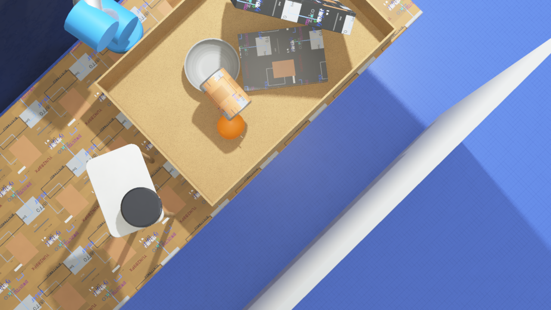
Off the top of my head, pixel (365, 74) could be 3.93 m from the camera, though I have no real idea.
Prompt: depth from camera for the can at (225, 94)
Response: 2.07 m

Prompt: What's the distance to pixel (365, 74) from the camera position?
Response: 2.97 m

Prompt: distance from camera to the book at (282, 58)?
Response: 2.19 m

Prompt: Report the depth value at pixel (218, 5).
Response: 2.22 m

